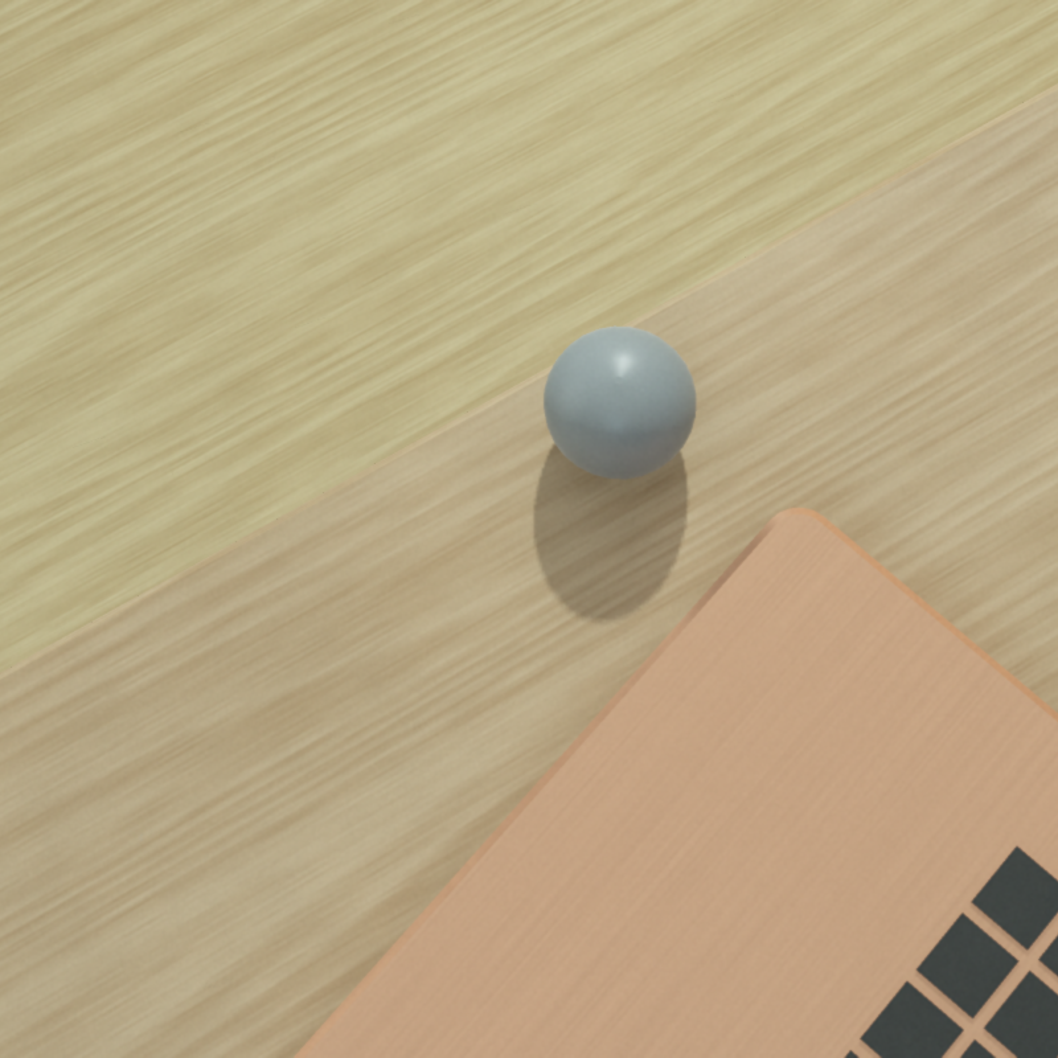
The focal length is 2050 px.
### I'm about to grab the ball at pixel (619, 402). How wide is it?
About 3.3 cm across.

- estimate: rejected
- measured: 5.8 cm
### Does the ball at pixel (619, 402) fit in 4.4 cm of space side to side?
No.

